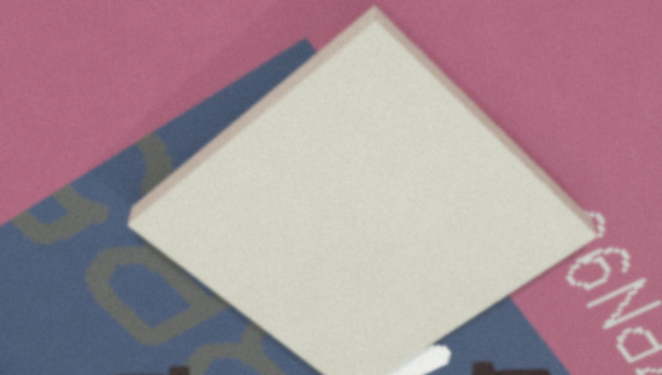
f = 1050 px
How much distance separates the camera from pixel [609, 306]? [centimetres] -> 16.2 centimetres
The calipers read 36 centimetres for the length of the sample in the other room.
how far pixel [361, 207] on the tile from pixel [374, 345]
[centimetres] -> 2.6 centimetres
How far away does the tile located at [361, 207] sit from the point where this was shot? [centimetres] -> 14.5 centimetres
